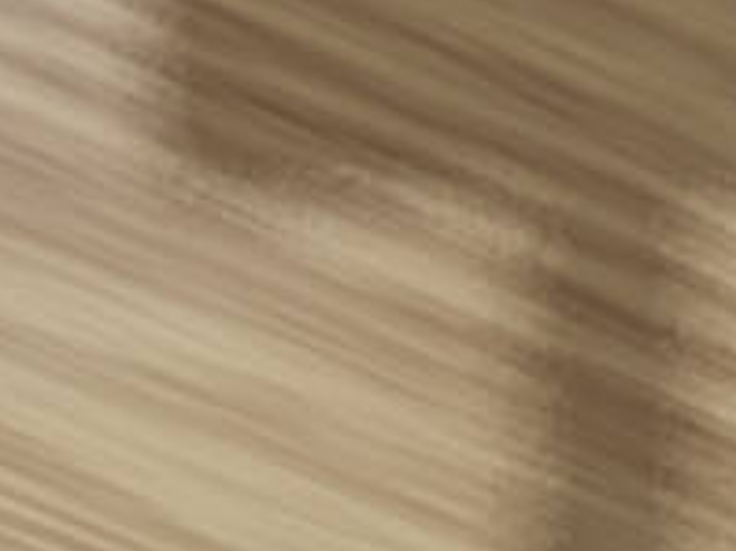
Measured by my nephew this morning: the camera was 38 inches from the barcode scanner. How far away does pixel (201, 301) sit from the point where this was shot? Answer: 5.8 inches
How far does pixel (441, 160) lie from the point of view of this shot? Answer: 5.8 inches
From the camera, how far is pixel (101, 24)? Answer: 5.5 inches
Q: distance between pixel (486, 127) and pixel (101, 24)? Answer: 1.3 inches
